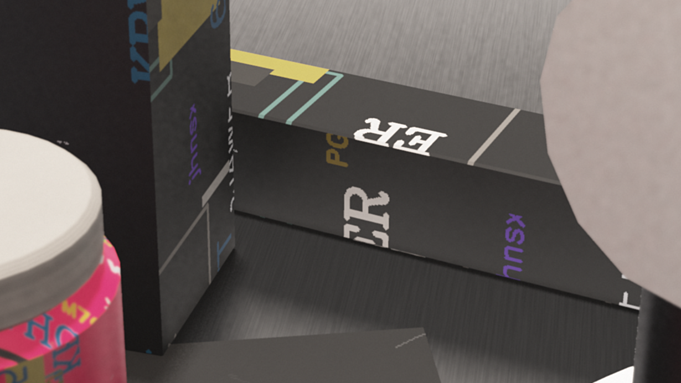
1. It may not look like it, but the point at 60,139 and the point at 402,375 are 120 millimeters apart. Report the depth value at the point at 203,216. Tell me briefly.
The camera is 544 millimeters from the point at 203,216.
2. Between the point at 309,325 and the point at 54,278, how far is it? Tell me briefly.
I get 192 millimeters.
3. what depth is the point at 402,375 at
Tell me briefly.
519 millimeters.
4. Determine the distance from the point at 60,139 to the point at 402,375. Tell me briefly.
Straight line: 120 millimeters.
